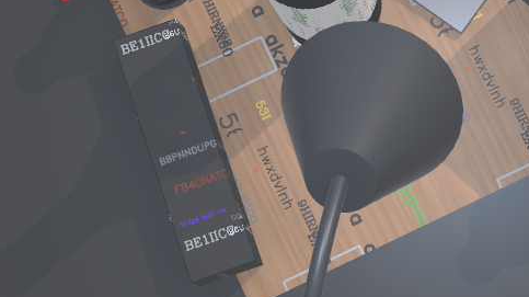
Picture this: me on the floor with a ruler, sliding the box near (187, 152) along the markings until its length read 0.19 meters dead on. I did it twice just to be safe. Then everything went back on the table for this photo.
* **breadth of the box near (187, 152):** 0.05 meters
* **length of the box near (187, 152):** 0.19 meters
